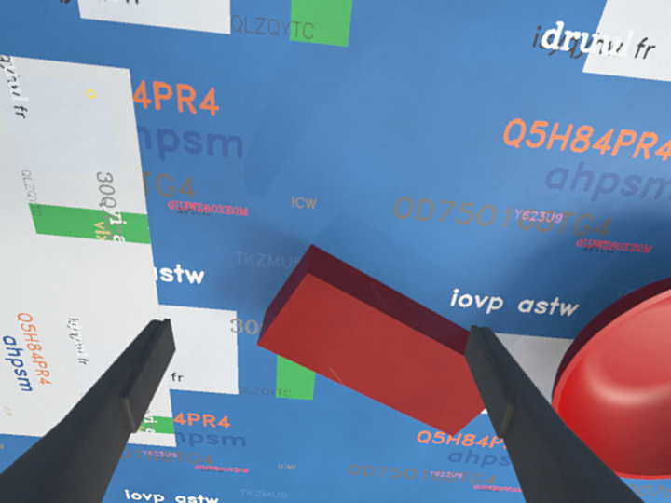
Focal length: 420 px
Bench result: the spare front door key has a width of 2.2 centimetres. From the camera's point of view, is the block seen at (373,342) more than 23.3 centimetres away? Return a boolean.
False
